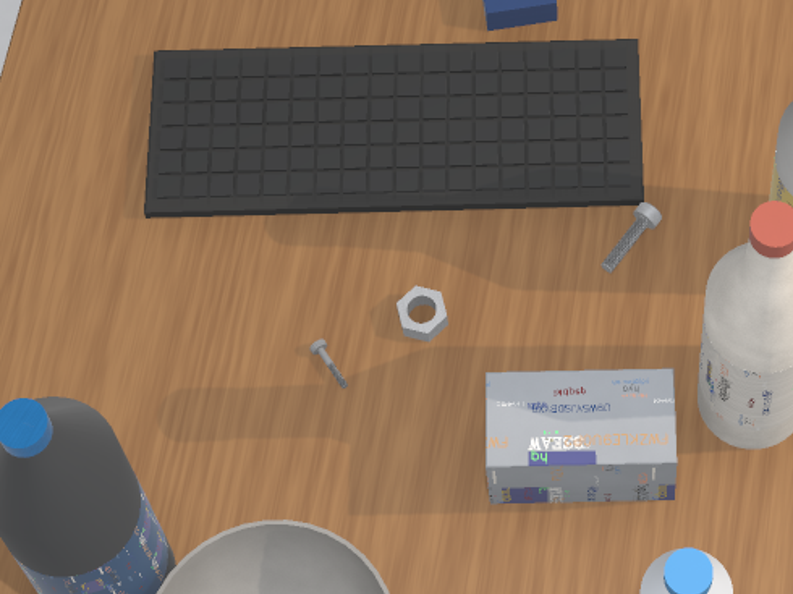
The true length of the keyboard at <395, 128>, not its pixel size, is 0.4 metres.
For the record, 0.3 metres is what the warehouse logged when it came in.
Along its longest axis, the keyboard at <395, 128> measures 0.3 metres.
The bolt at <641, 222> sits 1.6 metres from the camera.
